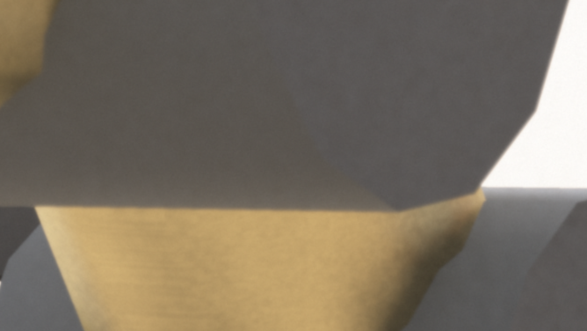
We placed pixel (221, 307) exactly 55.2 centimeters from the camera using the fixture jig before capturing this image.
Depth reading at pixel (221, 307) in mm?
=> 552 mm
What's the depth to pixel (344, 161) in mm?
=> about 430 mm
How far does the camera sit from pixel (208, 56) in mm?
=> about 420 mm
